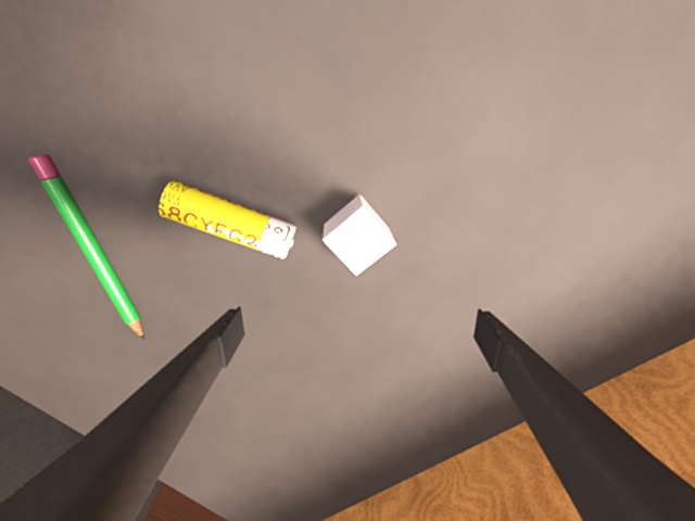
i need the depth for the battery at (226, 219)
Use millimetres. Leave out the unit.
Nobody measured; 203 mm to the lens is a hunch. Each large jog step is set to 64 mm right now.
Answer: 173
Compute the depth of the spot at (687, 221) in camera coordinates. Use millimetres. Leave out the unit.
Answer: 204
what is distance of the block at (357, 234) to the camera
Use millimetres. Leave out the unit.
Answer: 171
